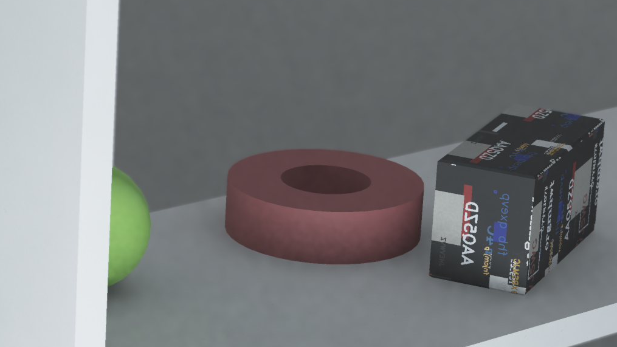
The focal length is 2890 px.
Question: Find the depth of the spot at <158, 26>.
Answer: Estimated at 3.857 m.

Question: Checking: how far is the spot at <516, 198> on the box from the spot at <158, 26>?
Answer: They're about 2.914 m apart.

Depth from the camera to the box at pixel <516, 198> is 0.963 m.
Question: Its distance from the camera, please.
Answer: It's 0.963 m, as stated.

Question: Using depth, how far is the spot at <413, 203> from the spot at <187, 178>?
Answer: Straight line: 2.902 m.

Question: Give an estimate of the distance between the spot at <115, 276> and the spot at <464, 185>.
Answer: I get 0.122 m.

